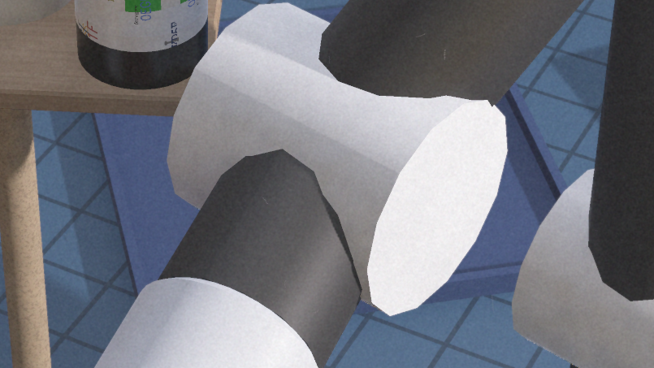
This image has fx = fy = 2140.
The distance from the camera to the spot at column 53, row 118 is 105.5 cm.
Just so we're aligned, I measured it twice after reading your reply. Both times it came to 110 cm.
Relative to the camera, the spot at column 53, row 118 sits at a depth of 110 cm.
